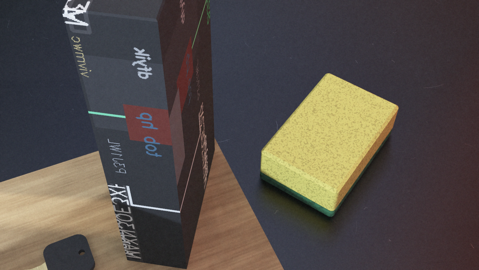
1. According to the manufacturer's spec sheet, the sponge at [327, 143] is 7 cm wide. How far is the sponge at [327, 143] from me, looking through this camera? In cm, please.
48 cm.
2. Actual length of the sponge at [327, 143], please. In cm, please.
It's 10 cm long.
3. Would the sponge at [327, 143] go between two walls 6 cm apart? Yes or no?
no
